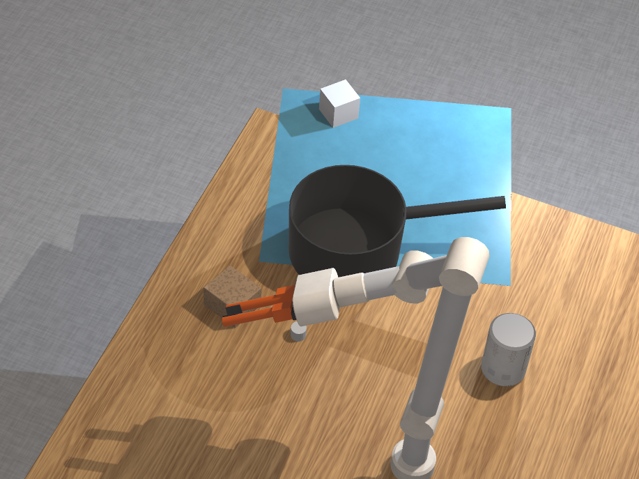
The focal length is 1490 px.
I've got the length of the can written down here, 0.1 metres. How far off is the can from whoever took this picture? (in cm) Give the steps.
True size ≈ 10.0 cm (from the question)
Endpoints: (499, 385), (517, 314)
Apparent size = √((517 - 499)² + (385 - 314)²) = 73 px
Depth = focal length · true size / apparent size = 1490 · 10.0 / 73 = 204.1 cm
